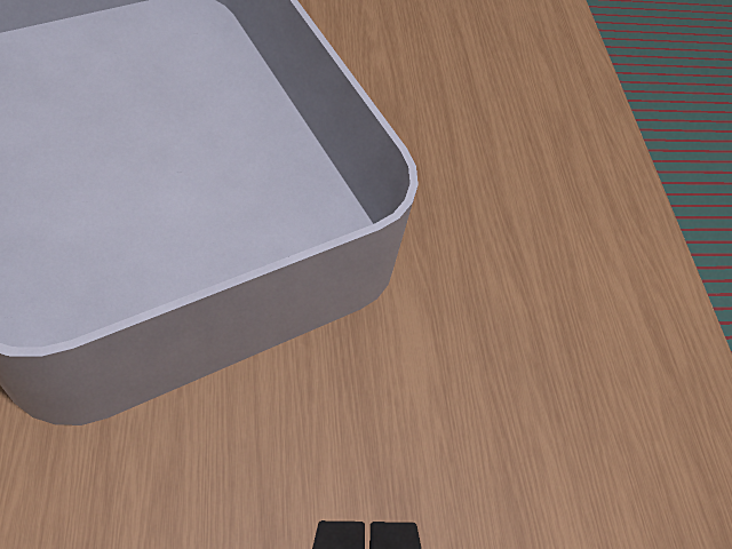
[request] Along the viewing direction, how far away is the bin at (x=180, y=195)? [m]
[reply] Approximately 0.382 m
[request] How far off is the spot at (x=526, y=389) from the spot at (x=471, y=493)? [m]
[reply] Approximately 0.062 m
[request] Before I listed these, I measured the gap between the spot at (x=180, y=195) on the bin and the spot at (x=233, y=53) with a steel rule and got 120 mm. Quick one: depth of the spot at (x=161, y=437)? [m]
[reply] Approximately 0.314 m
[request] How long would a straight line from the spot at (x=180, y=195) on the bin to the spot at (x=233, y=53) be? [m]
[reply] 0.12 m
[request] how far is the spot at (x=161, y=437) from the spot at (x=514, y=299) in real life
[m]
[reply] Approximately 0.194 m
